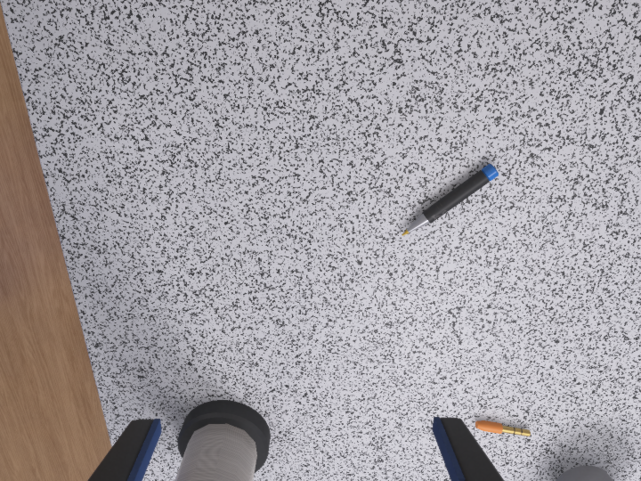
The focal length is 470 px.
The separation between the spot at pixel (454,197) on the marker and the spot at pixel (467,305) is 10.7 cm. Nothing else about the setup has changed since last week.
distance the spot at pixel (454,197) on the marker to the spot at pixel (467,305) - 10.7 cm
